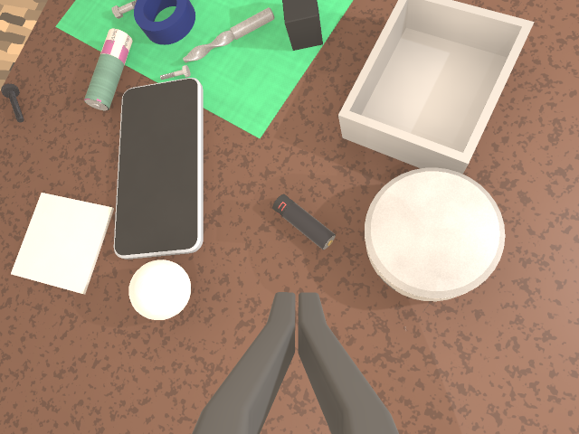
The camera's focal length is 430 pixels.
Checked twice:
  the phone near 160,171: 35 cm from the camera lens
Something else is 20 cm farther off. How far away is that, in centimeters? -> 55 cm
